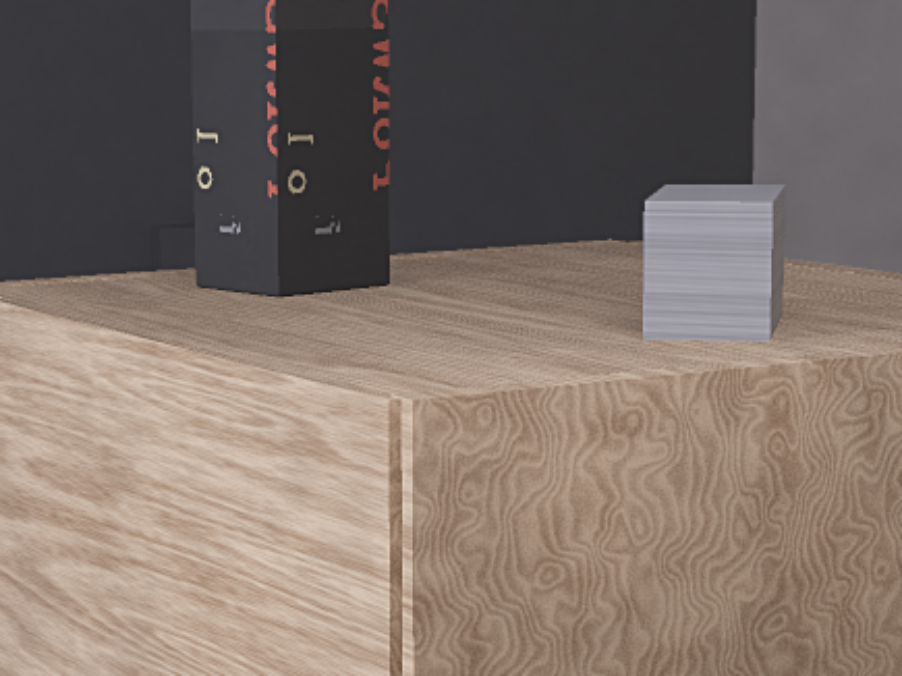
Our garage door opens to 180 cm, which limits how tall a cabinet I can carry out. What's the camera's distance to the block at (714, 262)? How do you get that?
Real size ≈ 3.9 cm
Edges: (643, 263), (782, 263)
Apparent size = 782 − 643 = 139 px
Focal length ≈ 2710 px
Distance = focal length × real size / apparent size = 2710 × 3.9 / 139 = 76.0 cm
